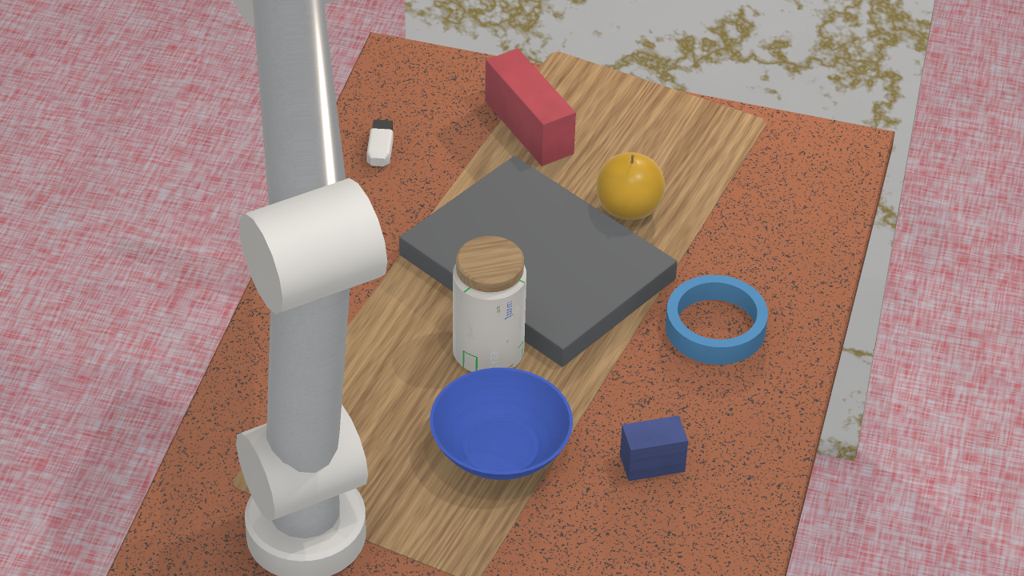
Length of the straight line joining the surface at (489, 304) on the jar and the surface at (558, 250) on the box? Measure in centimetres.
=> 18 cm
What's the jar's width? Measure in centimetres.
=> 7 cm
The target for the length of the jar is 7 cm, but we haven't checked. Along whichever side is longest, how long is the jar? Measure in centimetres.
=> 13 cm
